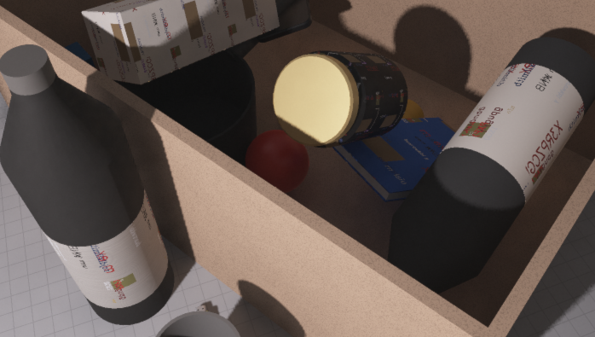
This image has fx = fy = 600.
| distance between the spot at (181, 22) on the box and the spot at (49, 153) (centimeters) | 24.5 |
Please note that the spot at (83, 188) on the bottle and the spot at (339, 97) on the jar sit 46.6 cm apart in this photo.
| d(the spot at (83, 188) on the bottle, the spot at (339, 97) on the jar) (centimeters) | 46.6 |
